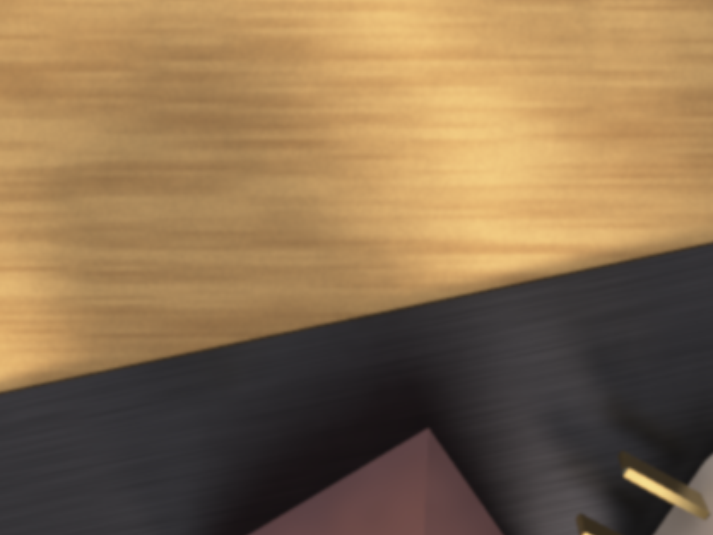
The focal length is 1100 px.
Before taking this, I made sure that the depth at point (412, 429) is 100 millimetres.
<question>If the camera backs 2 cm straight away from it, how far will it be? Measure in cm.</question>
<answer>12</answer>
